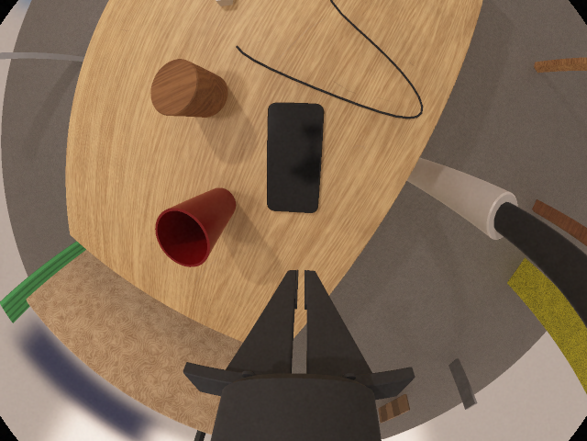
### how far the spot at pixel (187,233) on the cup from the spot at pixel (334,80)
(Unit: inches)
approximately 10.5in

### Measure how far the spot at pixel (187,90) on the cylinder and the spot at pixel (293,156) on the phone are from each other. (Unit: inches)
approximately 5.9in

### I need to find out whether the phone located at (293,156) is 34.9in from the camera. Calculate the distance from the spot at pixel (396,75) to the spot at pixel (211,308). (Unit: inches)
approximately 20in

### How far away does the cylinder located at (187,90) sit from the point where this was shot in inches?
approximately 6.8in

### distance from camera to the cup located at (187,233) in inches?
approximately 10in

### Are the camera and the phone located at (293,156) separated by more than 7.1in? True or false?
true

